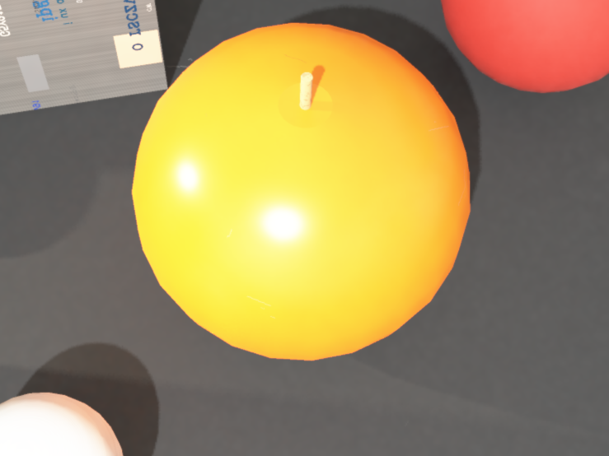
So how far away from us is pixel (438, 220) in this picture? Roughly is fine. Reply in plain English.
I'd say 24 cm.
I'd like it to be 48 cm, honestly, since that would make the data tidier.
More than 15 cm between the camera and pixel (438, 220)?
Yes
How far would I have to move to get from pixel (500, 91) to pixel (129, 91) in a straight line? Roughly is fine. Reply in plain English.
That's roughly 11 cm.
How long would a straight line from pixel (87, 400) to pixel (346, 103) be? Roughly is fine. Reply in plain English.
About 11 cm, straight-line.
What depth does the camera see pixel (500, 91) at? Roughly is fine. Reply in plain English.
Somewhere near 33 cm.
